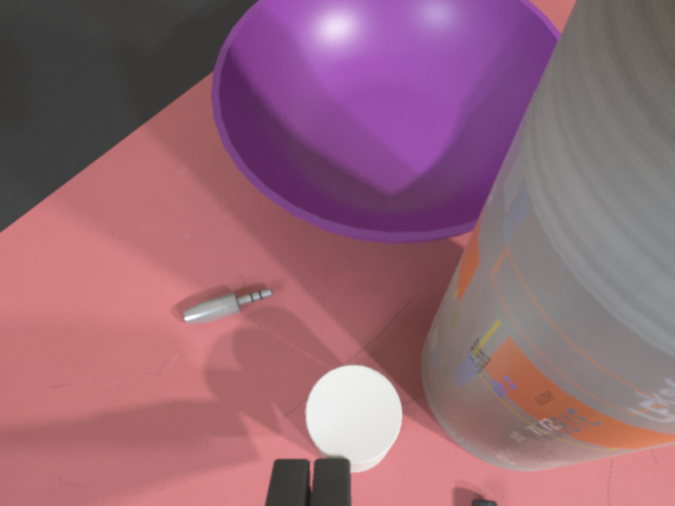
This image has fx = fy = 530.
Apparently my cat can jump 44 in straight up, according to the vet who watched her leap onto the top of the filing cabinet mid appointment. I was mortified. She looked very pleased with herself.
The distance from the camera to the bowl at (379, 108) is 10 in.
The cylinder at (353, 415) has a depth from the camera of 6 in.
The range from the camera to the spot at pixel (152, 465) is 7 in.
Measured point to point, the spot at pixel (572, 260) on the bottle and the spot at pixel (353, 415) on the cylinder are 4 in apart.
